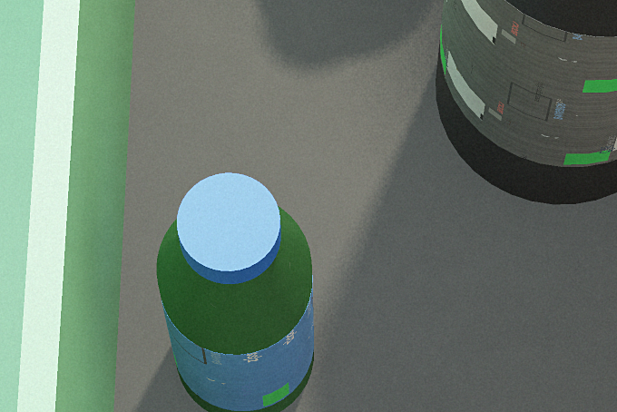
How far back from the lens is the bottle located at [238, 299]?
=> 74.8 centimetres from the camera.
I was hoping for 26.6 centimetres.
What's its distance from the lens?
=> Roughly 74.8 centimetres.
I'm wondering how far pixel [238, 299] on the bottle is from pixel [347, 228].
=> The distance is about 14.1 centimetres.
